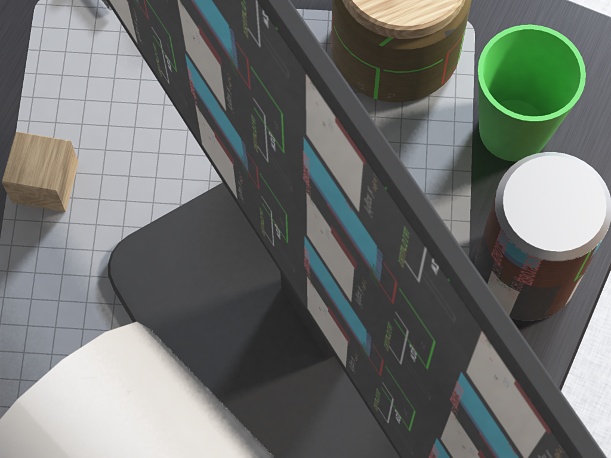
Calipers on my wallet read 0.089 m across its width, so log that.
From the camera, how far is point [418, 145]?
About 0.964 m.

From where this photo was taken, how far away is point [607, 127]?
About 0.969 m.

